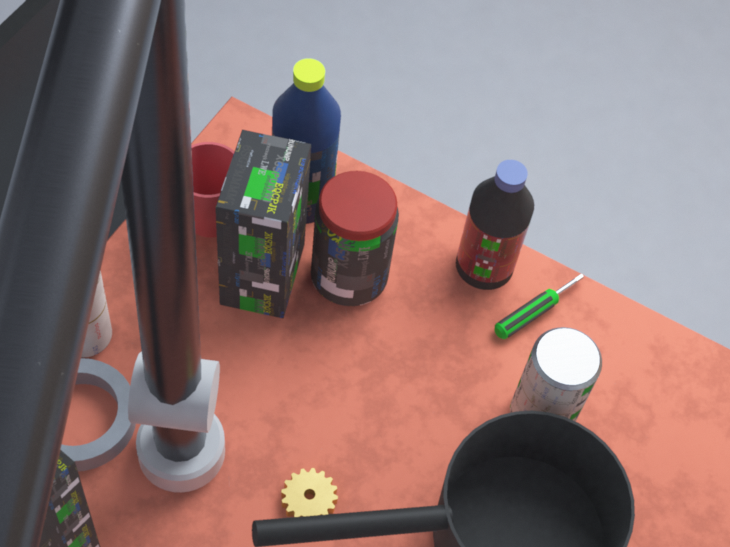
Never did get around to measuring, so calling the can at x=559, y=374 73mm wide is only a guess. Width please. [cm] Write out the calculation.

Distance from the camera ≈ 112.2 cm
Endpoints: (526, 364), (592, 390)
Size in pixels = √((592 - 526)² + (390 - 364)²) = 71 px
Focal length ≈ 1230 px
Physical size = distance from the camera × size in pixels / focal length = 112.2 × 71 / 1230 = 6.5 cm
